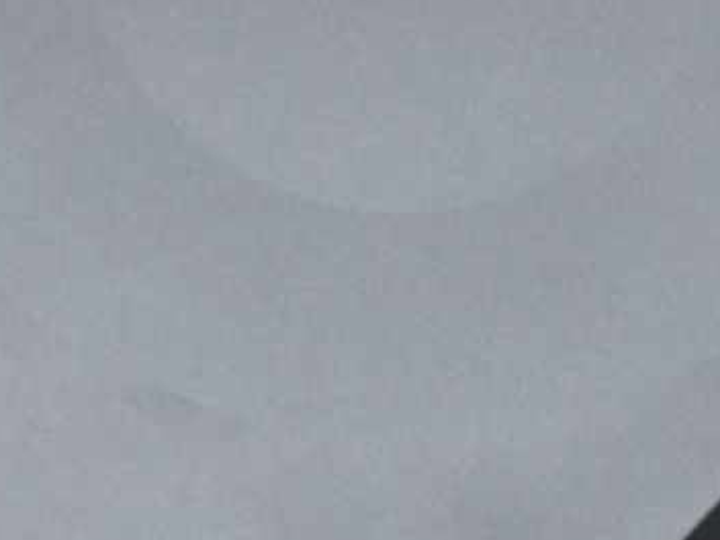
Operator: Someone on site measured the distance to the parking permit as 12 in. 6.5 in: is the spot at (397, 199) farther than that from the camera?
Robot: yes
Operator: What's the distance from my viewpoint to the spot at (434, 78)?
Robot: 8.1 in
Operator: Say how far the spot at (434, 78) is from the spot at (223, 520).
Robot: 5.5 in
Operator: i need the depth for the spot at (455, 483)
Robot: 10.2 in
